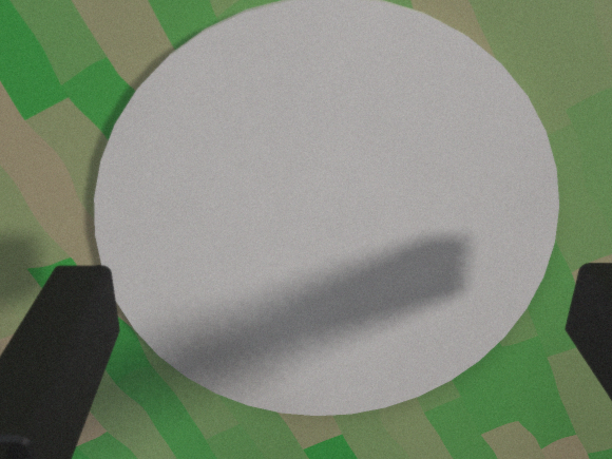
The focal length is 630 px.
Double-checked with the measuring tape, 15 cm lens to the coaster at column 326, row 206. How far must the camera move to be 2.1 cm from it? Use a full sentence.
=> That would be 12.9 cm.
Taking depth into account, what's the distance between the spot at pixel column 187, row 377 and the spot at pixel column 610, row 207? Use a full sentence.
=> A straight line from the spot at pixel column 187, row 377 to the spot at pixel column 610, row 207 would be 11.8 cm long.
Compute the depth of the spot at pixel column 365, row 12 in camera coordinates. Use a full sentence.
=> The spot at pixel column 365, row 12 sits 13 cm from the camera.
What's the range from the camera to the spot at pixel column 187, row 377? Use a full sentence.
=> The camera sees the spot at pixel column 187, row 377 at a depth of 17.2 cm.
